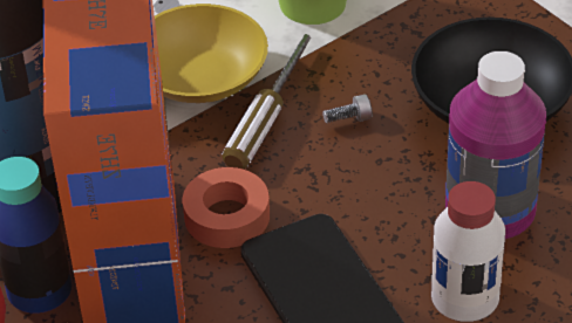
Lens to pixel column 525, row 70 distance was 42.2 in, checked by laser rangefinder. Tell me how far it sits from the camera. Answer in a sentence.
No need to estimate: it's 42.2 in.
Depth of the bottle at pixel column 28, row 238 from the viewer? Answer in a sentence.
It's 35.7 in away.
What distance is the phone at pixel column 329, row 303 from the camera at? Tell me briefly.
37 in from the camera.
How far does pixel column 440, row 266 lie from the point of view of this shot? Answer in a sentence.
It's 36 in away.
